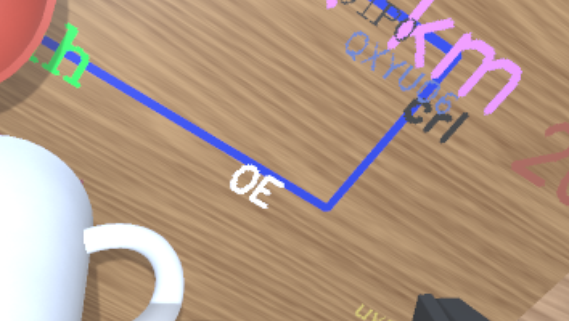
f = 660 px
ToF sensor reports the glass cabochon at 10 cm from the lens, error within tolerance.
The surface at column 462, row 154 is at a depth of 30 cm.
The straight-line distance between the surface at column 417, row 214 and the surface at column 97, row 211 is 14 cm.
